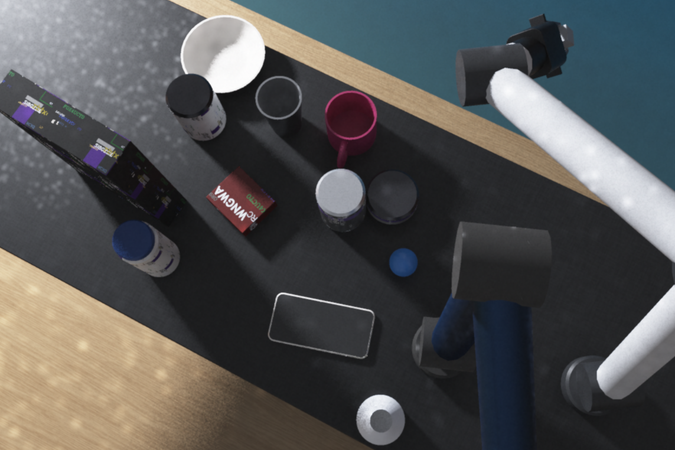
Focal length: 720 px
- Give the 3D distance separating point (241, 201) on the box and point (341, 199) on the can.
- About 0.183 m apart.
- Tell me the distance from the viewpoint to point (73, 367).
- 1.746 m or so.
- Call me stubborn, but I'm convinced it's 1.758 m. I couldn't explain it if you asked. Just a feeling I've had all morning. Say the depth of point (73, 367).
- The camera is 1.746 m from point (73, 367).
